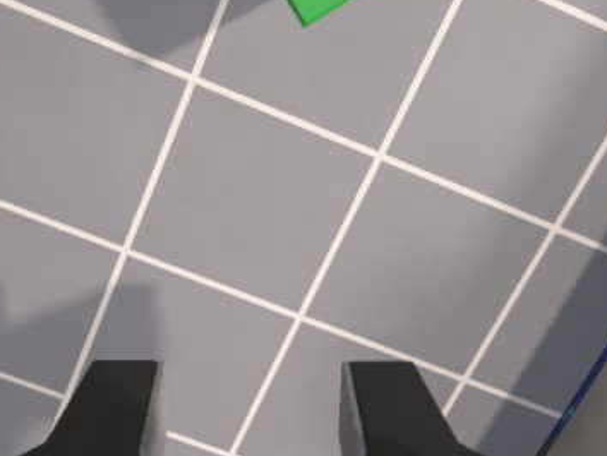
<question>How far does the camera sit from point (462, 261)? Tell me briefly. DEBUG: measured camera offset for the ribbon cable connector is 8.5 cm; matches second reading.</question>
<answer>Estimated at 17.5 cm.</answer>
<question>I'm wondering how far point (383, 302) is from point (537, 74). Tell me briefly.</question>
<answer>5.8 cm</answer>
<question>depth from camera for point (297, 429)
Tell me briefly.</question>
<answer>Roughly 19.1 cm from the viewpoint.</answer>
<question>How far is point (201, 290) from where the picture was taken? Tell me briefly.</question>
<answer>Looks like 17.6 cm.</answer>
